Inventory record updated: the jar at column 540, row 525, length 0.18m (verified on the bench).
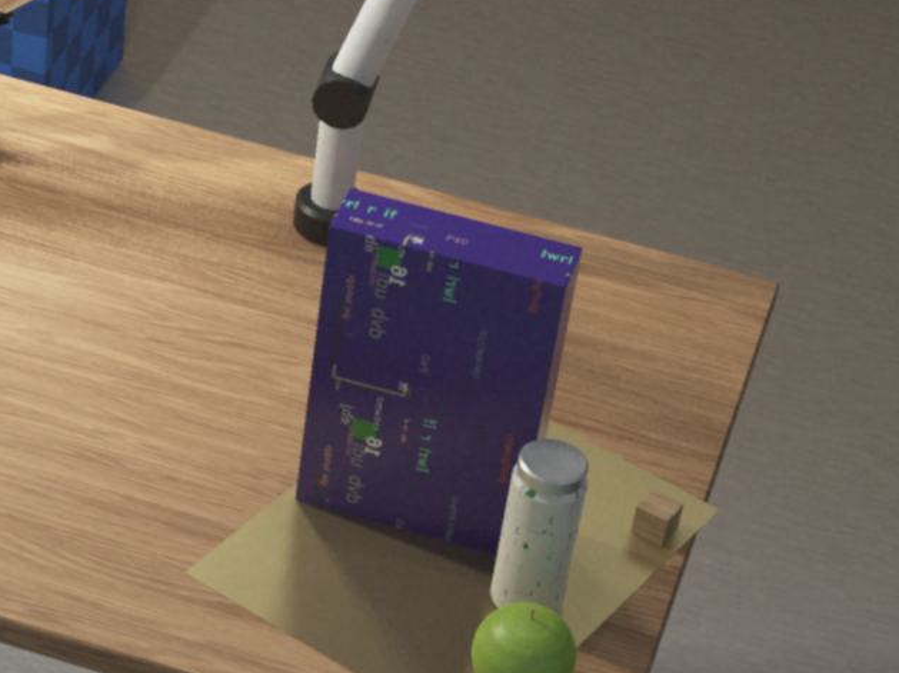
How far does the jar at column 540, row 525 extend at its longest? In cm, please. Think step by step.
Physical size = 18.0 cm (given)
So the length is 18.0 cm.
